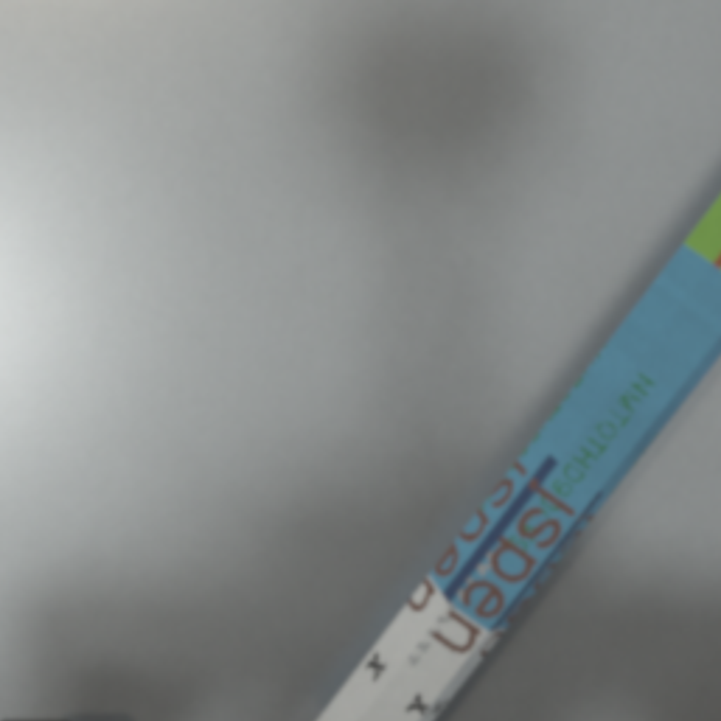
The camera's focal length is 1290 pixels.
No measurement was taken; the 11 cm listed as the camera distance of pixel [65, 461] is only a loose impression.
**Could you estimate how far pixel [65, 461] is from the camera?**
Around 14.9 cm

